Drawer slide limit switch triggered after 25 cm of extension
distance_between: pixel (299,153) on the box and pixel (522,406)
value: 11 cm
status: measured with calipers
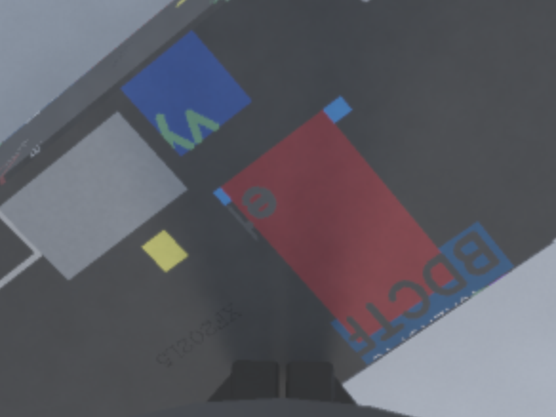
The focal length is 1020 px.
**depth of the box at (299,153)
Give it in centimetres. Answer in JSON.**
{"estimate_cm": 15.6}

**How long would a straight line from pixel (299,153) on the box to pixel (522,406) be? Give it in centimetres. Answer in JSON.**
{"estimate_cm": 11}

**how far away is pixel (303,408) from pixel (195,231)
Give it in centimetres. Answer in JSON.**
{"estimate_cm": 7.7}

